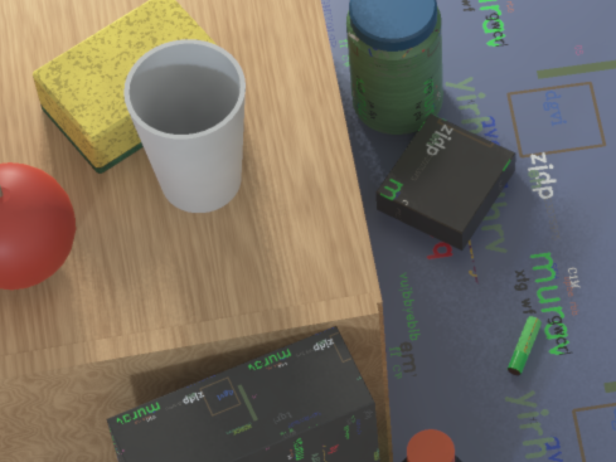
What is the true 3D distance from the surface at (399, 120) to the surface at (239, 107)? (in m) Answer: 0.39
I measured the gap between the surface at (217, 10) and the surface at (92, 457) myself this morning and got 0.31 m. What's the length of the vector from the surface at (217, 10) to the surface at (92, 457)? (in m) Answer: 0.31
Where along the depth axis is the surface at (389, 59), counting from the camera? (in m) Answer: 1.81
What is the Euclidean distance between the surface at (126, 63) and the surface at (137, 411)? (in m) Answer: 0.23
